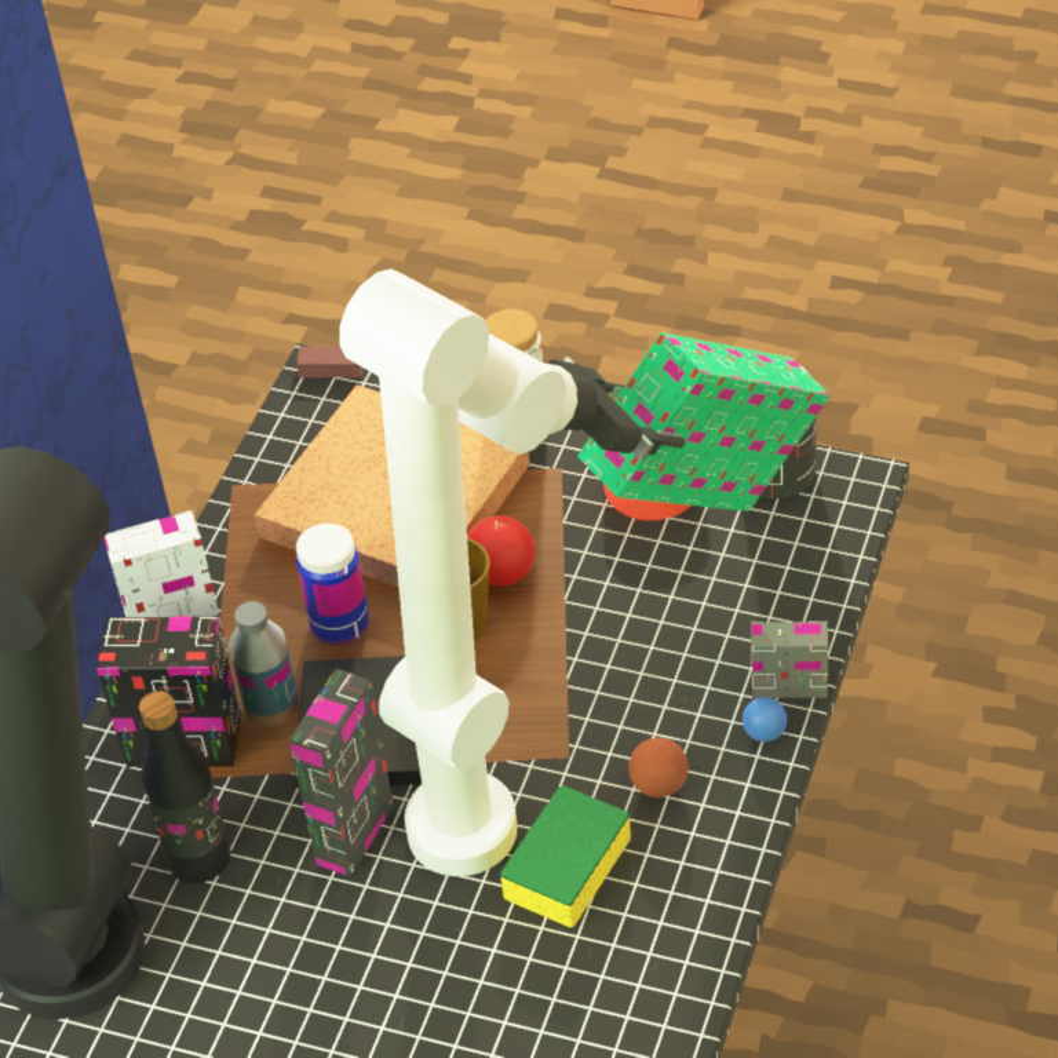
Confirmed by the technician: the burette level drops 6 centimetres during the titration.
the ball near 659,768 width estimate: 5 centimetres
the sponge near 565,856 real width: 8 centimetres
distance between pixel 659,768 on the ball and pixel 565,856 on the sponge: 13 centimetres
